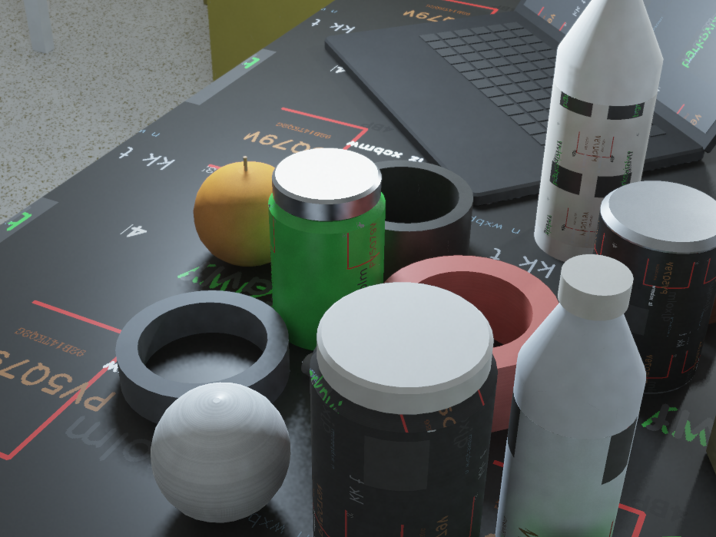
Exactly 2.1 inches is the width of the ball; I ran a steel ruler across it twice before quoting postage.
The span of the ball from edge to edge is 2.1 inches.
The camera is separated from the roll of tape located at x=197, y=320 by 20.3 inches.
